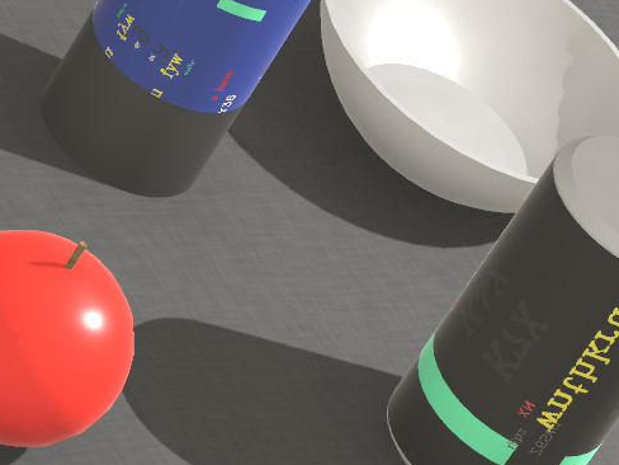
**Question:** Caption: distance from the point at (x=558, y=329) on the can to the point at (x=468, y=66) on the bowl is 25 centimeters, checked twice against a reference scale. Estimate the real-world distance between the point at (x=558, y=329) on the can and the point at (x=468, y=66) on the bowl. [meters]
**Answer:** 0.25 meters

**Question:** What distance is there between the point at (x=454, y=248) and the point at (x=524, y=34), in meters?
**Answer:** roughly 0.11 meters

